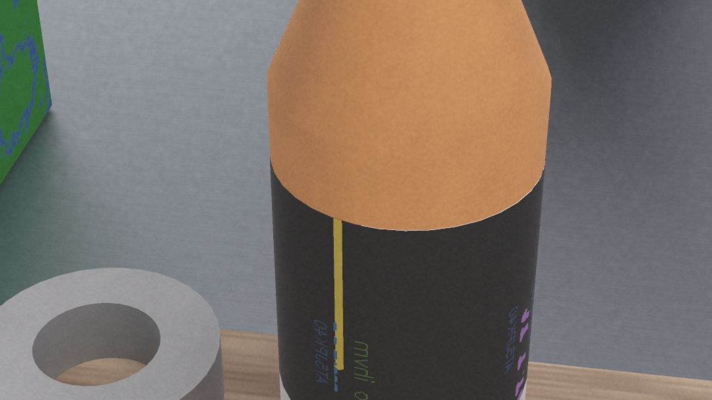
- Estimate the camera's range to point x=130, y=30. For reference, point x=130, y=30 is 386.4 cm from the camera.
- 386.4 cm.
